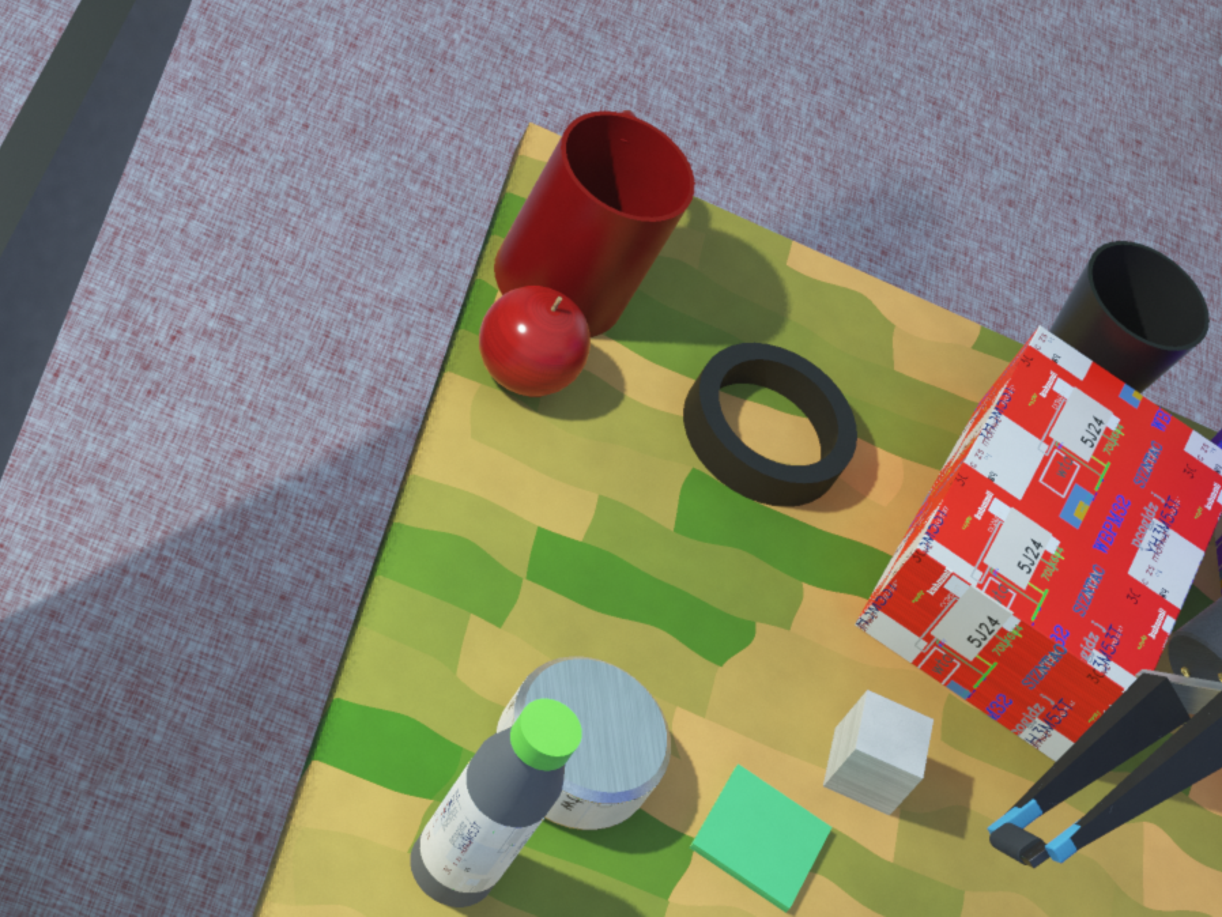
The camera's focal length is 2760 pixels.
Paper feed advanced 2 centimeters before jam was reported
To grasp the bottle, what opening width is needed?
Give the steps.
Depth ≈ 127.9 cm
Edge pixels: (461, 775), (536, 828)
Size in pixels = √((536 - 461)² + (828 - 775)²) = 92 px
Real size = depth × size in pixels / focal length = 127.9 × 92 / 2760 = 4.3 cm
